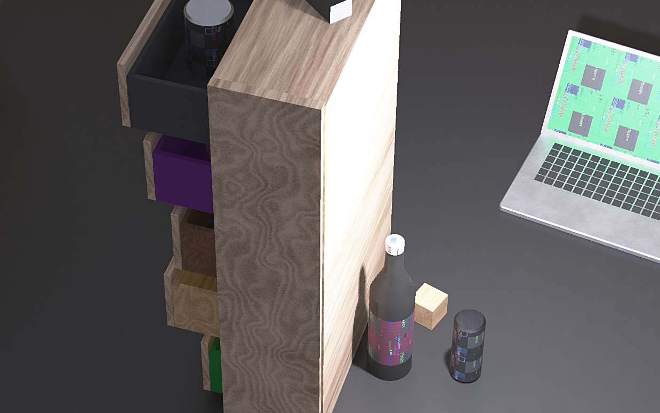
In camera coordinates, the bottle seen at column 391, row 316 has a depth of 3.07 meters.
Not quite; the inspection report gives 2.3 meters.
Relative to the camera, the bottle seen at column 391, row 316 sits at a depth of 2.3 meters.
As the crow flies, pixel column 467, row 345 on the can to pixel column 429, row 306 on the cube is 0.11 meters.
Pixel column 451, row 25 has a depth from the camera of 2.88 meters.
